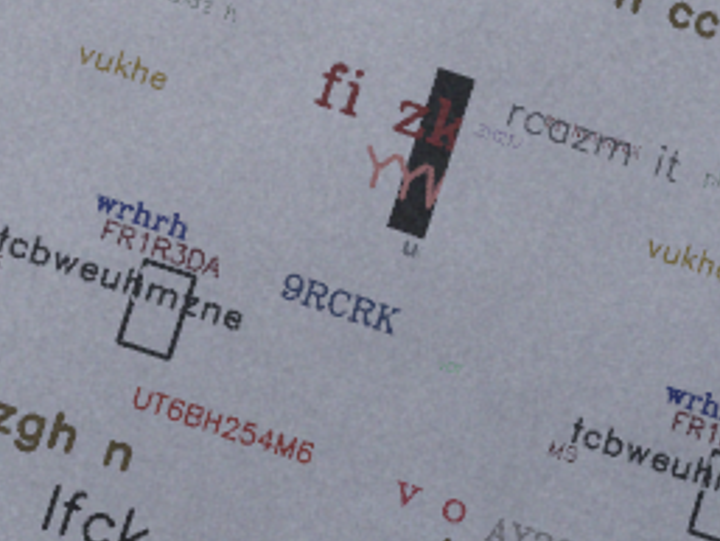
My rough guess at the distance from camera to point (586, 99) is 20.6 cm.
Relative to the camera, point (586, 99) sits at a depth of 13.6 cm.
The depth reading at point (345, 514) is 12.4 cm.
